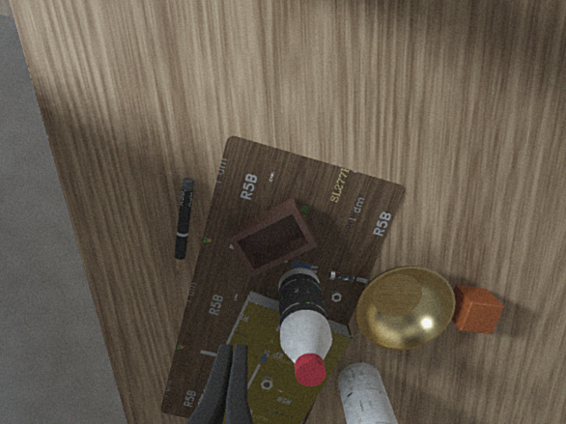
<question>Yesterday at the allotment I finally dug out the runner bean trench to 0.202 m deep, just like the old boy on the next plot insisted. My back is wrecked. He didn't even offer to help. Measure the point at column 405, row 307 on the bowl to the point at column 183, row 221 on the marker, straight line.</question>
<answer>0.333 m</answer>
